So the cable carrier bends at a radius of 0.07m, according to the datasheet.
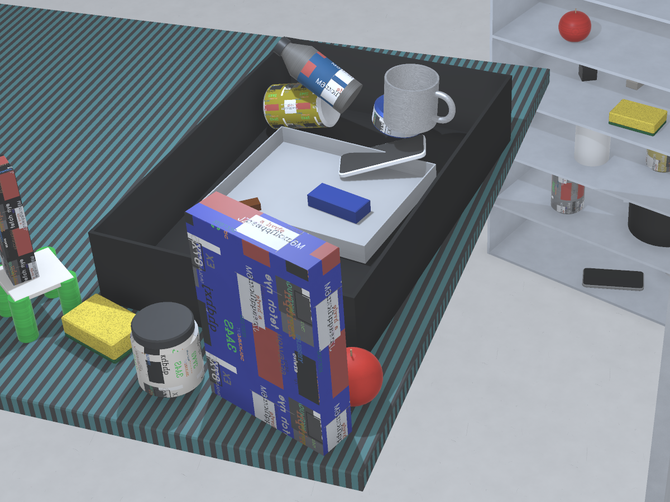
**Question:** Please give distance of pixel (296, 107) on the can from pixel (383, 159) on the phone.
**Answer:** About 0.17m.

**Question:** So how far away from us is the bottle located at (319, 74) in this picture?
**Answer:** 2.08m.

